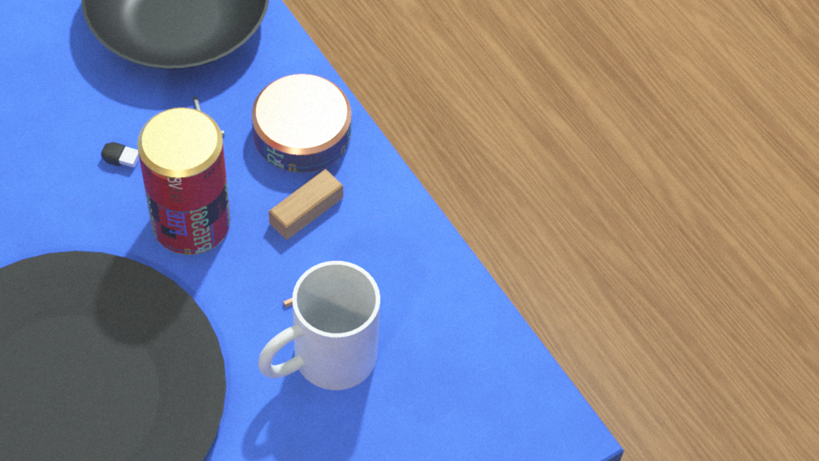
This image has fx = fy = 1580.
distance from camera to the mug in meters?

1.26 m

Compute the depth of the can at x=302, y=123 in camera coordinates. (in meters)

1.33 m

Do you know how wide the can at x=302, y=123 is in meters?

0.08 m

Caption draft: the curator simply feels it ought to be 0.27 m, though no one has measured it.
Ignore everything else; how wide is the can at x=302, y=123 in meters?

0.08 m

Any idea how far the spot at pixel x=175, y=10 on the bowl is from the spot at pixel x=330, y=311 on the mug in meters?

0.35 m

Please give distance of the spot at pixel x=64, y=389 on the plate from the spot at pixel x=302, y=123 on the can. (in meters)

0.3 m

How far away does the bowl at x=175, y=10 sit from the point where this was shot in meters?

1.44 m

